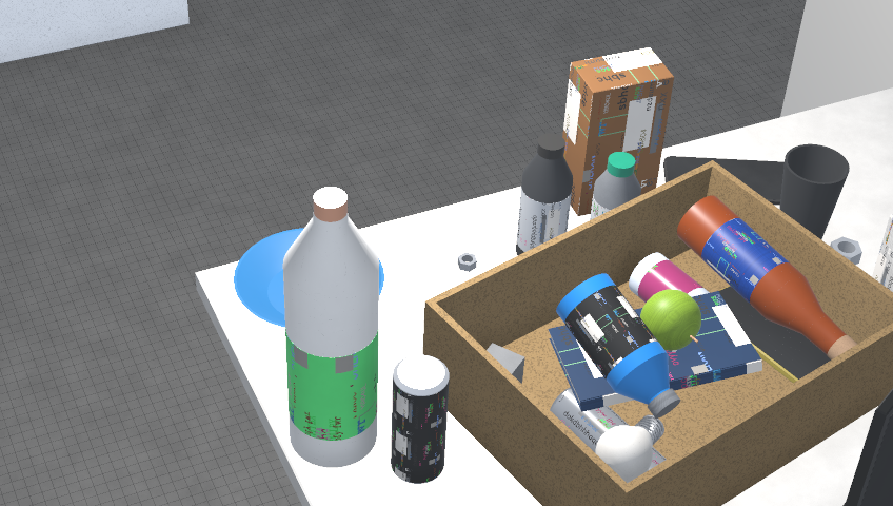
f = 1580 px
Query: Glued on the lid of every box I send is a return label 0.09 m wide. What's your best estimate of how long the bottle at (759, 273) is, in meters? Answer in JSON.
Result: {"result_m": 0.23}
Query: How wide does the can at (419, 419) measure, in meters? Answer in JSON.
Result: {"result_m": 0.05}
